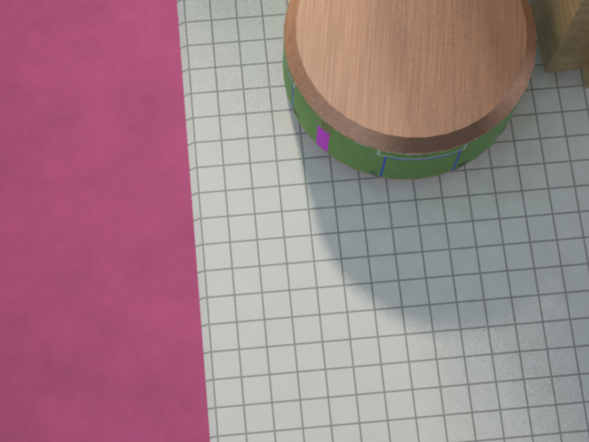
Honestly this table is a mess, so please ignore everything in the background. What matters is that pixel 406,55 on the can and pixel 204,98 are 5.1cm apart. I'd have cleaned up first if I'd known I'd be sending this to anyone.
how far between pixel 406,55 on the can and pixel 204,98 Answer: 5.1cm.
